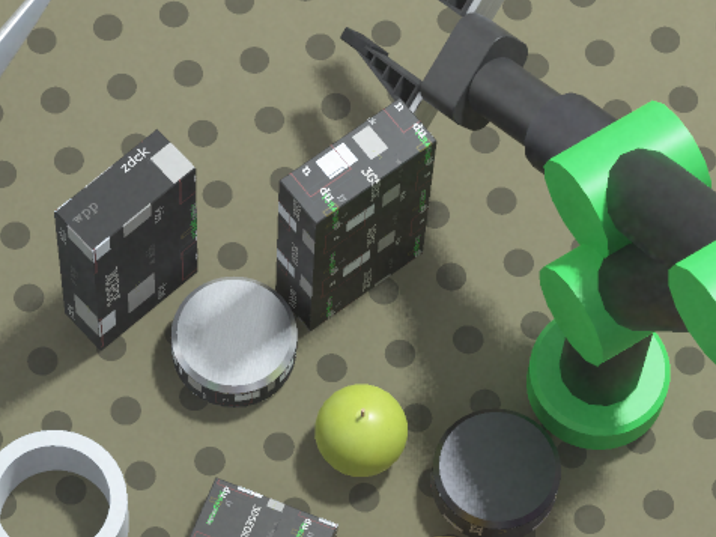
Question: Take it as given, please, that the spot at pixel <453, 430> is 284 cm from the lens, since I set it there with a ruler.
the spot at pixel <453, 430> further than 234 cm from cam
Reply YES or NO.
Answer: YES

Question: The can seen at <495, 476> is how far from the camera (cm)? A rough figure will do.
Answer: ~283 cm

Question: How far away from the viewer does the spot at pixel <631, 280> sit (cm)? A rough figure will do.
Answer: ~260 cm

